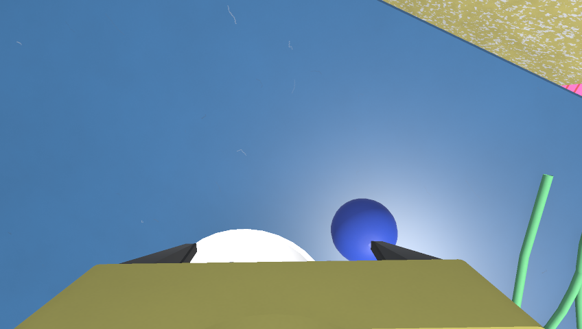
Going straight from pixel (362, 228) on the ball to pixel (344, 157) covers 5 cm.
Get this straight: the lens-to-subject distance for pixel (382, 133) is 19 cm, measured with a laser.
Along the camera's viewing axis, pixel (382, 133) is 19 cm out.
